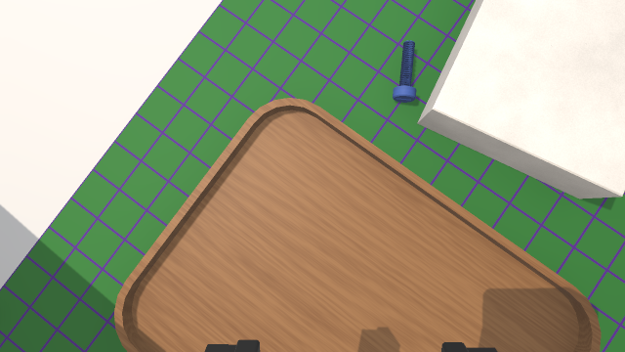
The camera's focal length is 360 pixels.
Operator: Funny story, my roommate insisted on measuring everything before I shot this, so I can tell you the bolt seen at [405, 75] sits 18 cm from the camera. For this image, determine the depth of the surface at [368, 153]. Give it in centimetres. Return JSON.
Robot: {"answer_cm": 17.9}
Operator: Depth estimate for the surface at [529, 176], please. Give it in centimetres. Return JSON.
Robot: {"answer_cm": 18.1}
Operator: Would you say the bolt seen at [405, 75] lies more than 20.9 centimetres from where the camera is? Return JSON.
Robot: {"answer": false}
